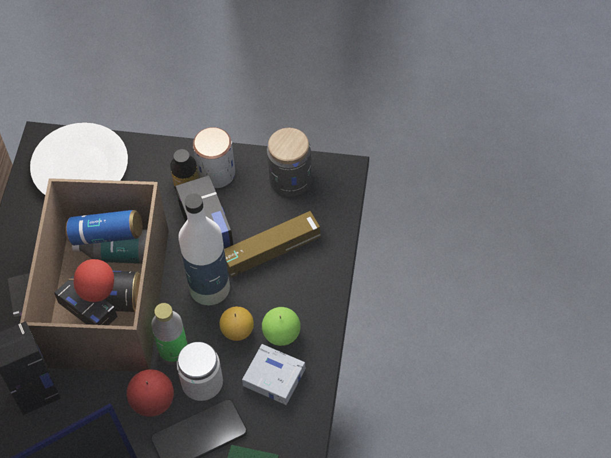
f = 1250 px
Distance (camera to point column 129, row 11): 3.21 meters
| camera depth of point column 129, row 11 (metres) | 3.21 |
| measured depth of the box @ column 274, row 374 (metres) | 1.97 |
